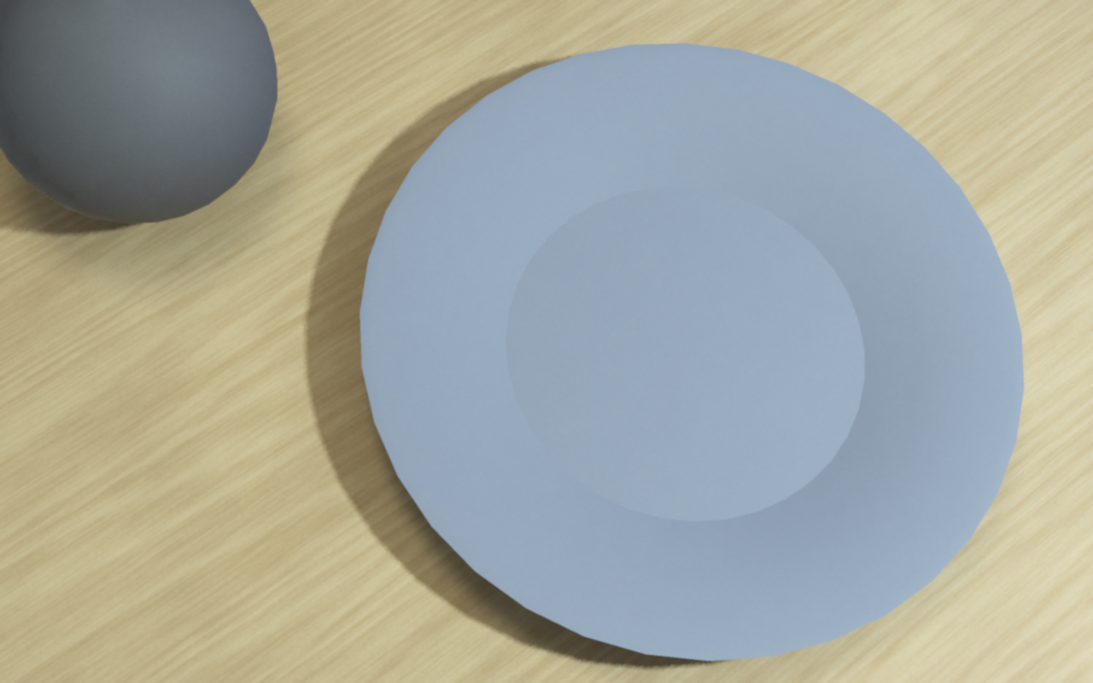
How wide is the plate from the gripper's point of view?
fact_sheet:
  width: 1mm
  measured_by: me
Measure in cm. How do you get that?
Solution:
1mm can't be right, so I'll go by the picture.
Distance from the camera: about 33.1 cm
Opposite edges: (403, 180), (979, 523)
Size in pixels = sqrt((979 - 403)^2 + (523 - 180)^2) = 670 px
Focal length: about 1410 px
Physical size = distance from the camera * size in pixels / focal length = 33.1 * 670 / 1410 = 15.7 cm
